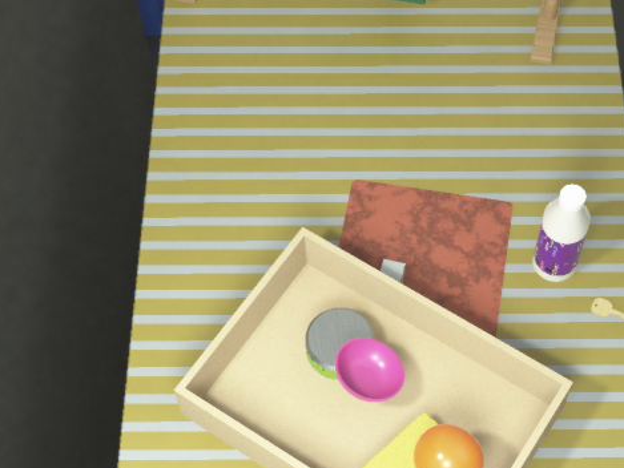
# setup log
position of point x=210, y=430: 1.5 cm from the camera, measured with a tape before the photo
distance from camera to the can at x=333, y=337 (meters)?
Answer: 1.5 m
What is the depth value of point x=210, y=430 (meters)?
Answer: It looks closer to 1.47 m, so I'd double-check that 1.5 cm.
